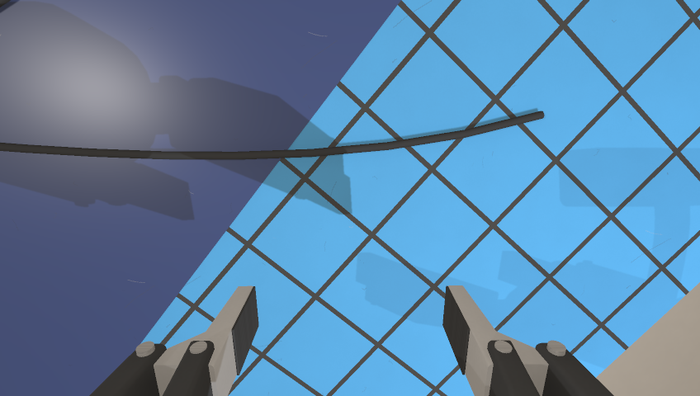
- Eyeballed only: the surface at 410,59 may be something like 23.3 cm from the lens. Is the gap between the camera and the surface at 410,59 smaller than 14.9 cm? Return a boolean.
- False
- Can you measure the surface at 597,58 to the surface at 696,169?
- Approx. 9.4 cm
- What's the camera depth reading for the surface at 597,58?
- Approx. 18.9 cm
